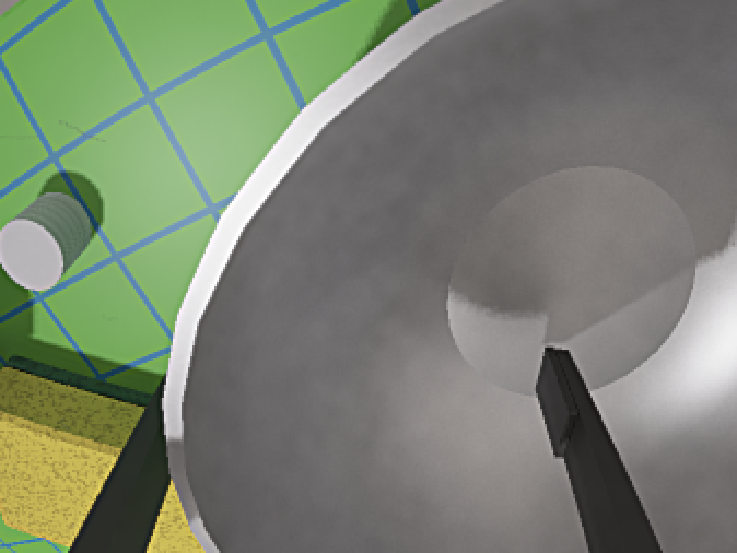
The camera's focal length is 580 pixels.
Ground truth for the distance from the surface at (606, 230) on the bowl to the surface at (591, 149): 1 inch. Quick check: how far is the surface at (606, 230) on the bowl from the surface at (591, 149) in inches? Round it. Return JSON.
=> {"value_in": 1}
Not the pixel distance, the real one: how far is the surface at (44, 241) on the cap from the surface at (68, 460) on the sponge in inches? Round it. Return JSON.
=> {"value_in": 3}
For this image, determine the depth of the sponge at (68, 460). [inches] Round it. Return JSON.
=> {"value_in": 6}
